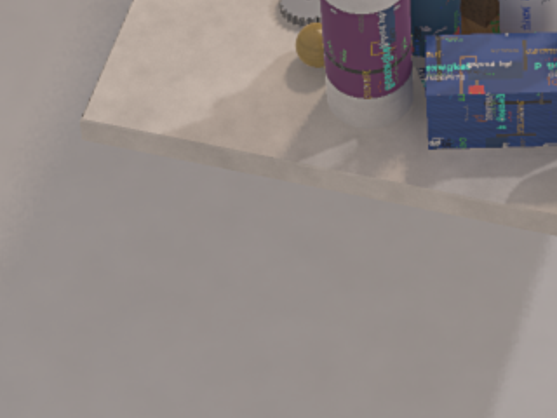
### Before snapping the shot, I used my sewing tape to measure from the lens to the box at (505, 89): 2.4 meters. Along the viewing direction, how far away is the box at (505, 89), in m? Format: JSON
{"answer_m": 2.4}

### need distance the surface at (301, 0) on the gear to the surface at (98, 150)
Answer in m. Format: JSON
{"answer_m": 0.54}

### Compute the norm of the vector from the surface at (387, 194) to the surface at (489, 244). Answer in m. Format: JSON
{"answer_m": 0.52}

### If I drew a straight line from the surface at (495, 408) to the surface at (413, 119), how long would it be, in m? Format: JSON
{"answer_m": 0.45}

